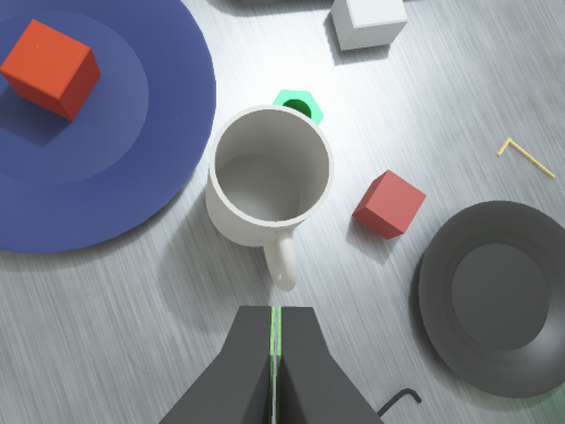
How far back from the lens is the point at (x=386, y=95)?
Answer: About 0.42 m.
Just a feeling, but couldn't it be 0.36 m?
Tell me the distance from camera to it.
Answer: About 0.42 m.
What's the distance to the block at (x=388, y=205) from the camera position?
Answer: About 0.37 m.
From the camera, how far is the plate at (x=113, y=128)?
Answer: About 0.37 m.
